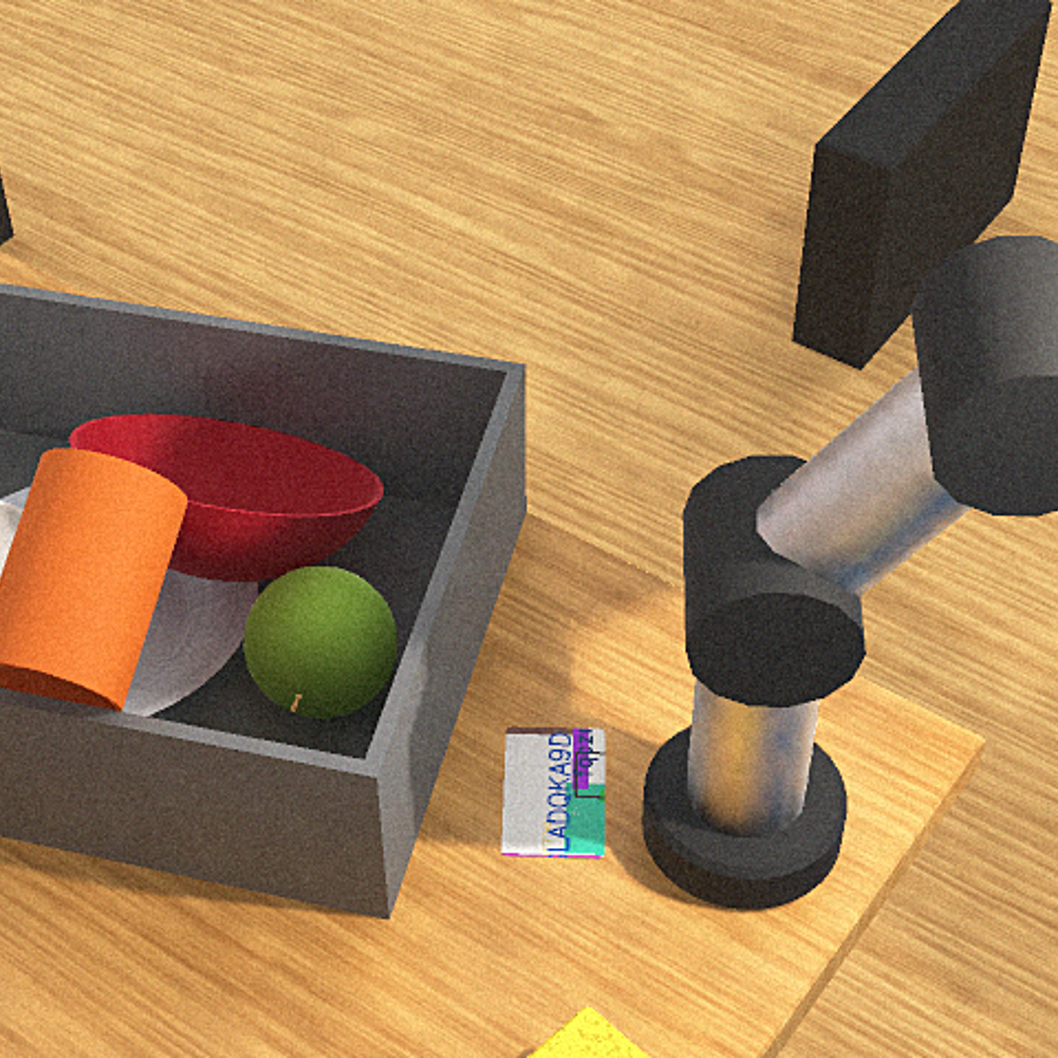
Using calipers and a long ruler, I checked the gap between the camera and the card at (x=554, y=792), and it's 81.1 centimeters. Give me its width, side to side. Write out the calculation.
Depth ≈ 81.1 cm (your figure)
Opposite edges: (503, 793), (602, 793)
Size in the image = 602 - 503 = 99 px
Focal length ≈ 2100 px
Physical size = depth * size in the image / focal length = 81.1 * 99 / 2100 = 3.8 cm
